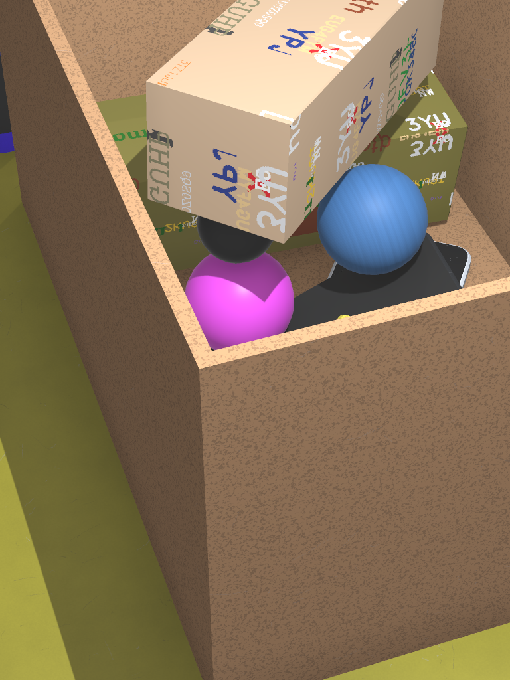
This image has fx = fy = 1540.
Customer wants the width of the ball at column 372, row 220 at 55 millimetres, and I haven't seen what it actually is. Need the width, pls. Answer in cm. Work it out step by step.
Distance from the camera ≈ 77.8 cm
Edges: (333, 186), (414, 255)
Size in the image = √((414 - 333)² + (255 - 186)²) = 106 px
True size = distance from the camera × size in the image / focal length = 77.8 × 106 / 1540 = 5.4 cm
